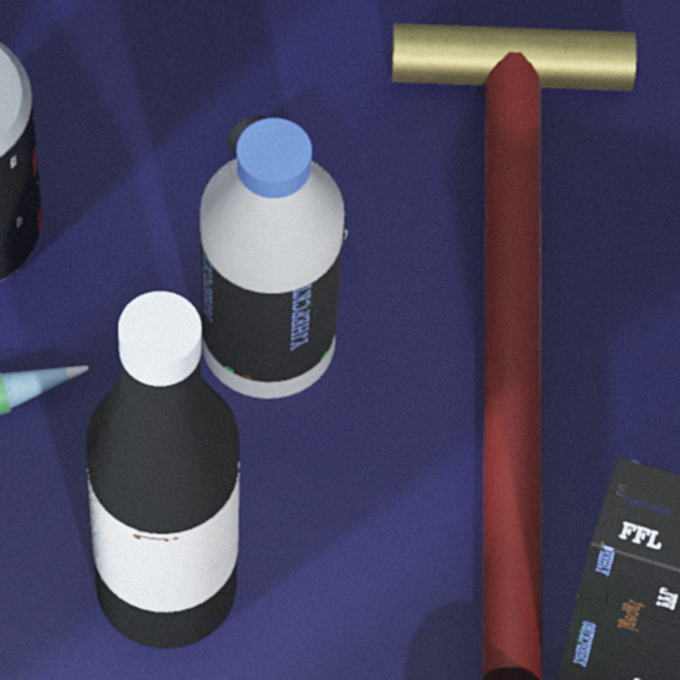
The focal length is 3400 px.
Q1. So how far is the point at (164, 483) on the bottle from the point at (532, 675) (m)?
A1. 0.2

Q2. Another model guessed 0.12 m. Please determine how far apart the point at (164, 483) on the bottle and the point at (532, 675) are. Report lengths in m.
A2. 0.2

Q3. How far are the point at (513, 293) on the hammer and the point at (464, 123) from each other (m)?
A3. 0.11

